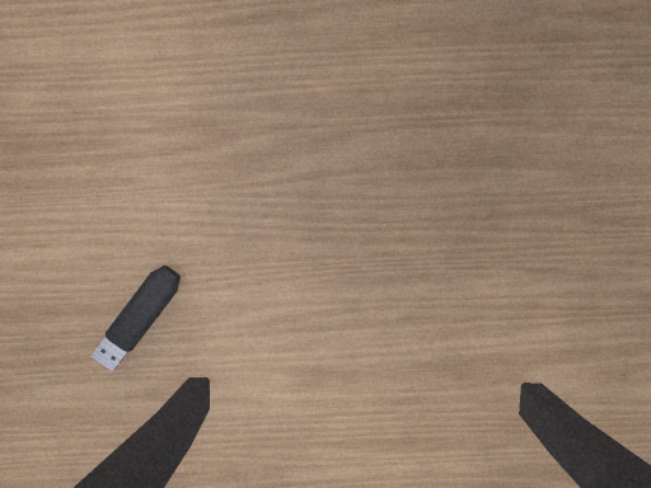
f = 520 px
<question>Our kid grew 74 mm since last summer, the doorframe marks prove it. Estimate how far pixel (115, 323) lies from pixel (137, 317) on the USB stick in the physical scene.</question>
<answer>Around 11 mm</answer>
